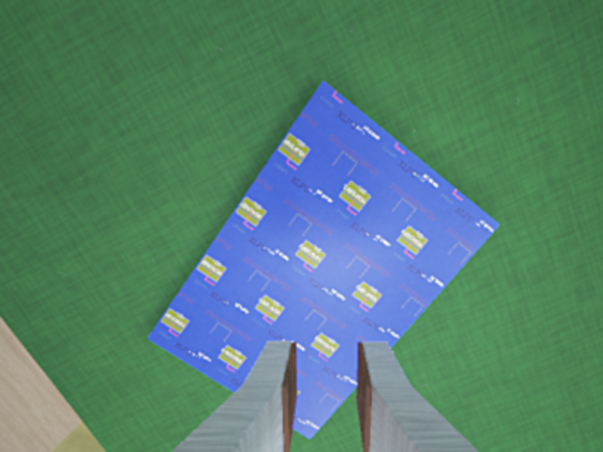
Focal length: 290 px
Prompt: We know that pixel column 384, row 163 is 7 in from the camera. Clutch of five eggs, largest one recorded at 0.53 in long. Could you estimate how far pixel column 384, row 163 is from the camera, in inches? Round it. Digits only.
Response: 7

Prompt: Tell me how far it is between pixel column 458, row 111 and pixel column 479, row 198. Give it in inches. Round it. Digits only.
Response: 2

